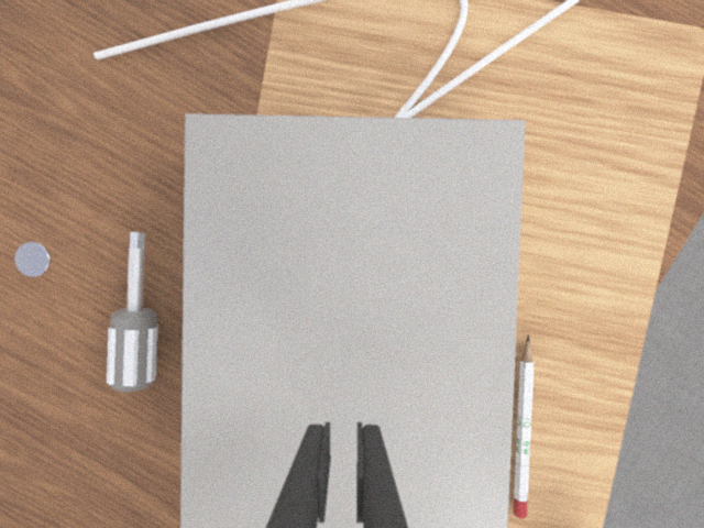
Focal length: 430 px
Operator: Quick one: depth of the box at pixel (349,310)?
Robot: Its depth is about 207 mm.
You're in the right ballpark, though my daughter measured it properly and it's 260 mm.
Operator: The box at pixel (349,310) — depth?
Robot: The depth is 260 mm.
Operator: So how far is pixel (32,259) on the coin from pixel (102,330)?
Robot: I get 81 mm.
